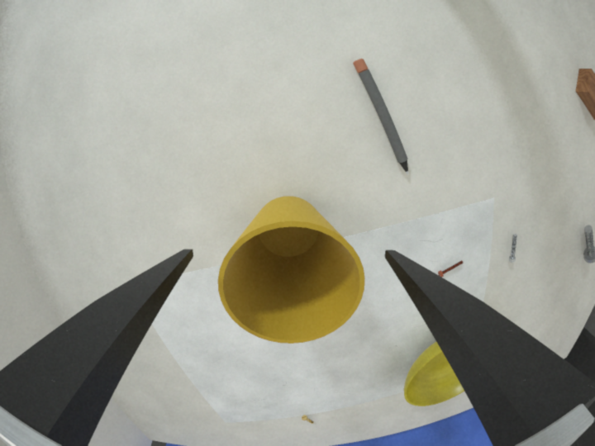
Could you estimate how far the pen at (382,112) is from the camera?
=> The camera depth at the pen at (382,112) is 20 centimetres.
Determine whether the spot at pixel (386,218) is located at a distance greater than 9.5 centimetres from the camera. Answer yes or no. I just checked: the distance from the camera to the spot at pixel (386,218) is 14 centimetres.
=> yes
